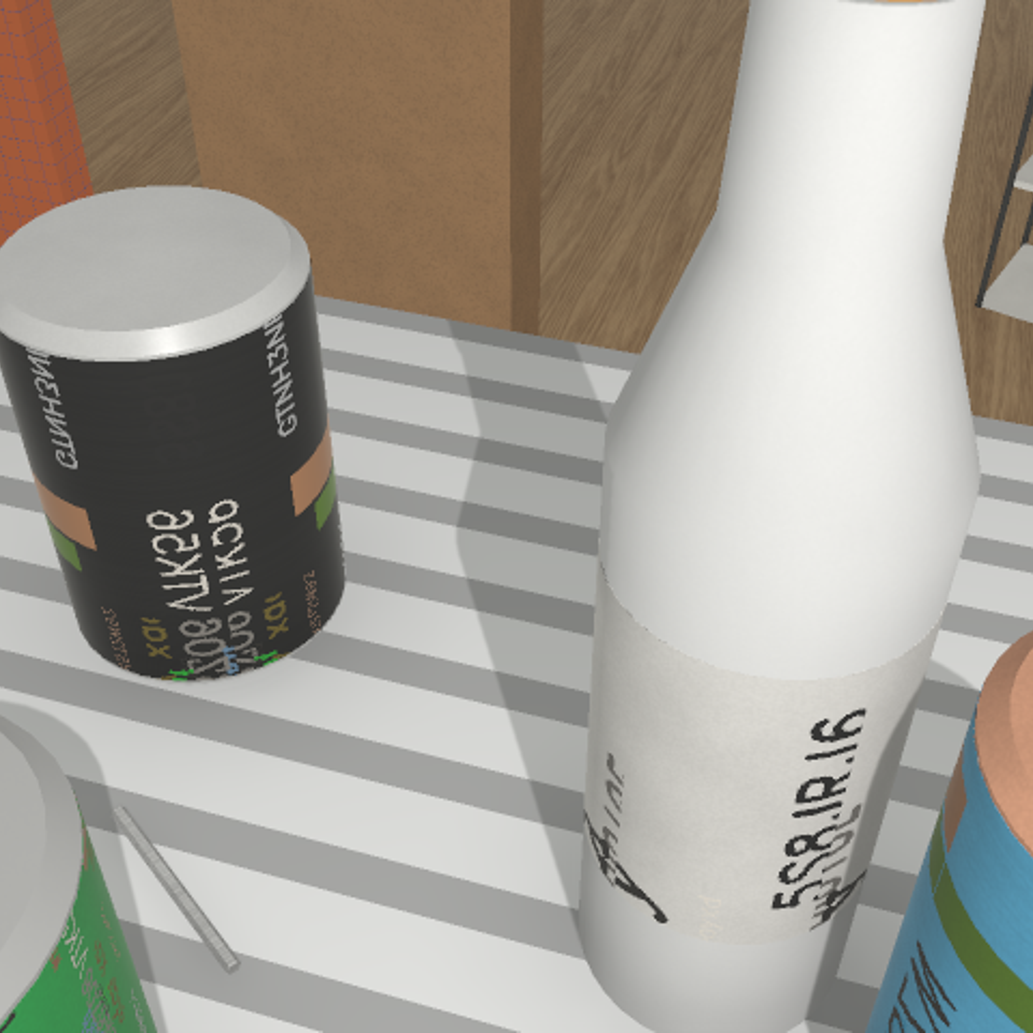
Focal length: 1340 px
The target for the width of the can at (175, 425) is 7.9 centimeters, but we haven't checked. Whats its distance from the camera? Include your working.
Actual span ~ 7.1 cm
Edge pixels: (32, 476), (323, 389)
Apparent span = sqrt((323 - 32)**2 + (476 - 389)**2) = 304 px
Distance from the camera = focal length * actual span / apparent span = 1340 * 7.1 / 304 = 31.3 cm
